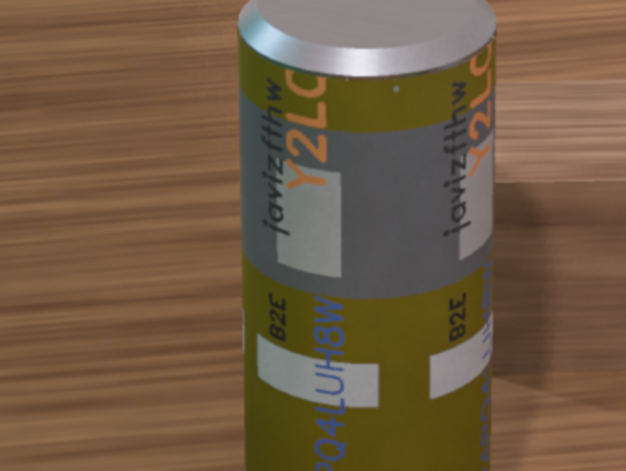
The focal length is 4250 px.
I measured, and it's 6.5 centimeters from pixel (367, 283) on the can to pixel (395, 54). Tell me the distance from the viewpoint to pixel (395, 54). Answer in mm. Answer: 1100mm
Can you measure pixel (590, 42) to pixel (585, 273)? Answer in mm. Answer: 244mm
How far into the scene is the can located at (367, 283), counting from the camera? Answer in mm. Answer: 1126mm
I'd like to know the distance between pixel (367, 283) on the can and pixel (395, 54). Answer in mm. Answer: 65mm
